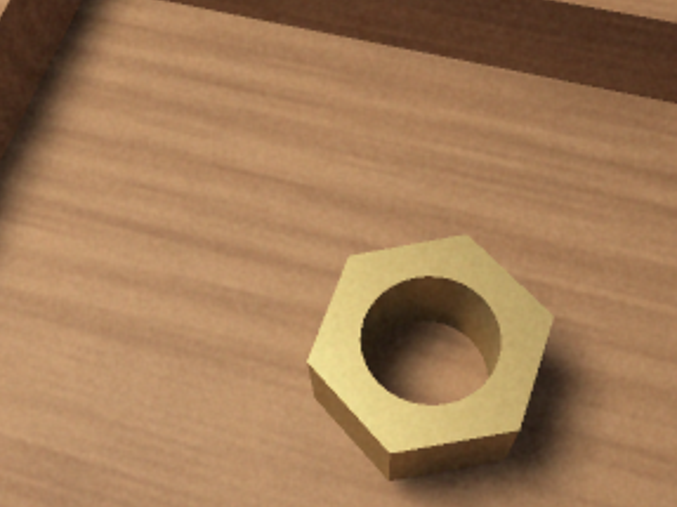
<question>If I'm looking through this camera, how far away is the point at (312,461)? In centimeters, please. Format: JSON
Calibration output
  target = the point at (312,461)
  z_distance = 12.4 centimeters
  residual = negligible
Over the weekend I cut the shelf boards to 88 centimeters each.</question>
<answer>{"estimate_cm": 12.4}</answer>
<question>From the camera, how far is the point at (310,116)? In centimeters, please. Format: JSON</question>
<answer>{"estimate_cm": 15.2}</answer>
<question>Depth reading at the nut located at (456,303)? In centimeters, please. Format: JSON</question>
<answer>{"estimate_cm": 12.5}</answer>
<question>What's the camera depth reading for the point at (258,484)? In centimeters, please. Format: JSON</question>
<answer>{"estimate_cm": 12.3}</answer>
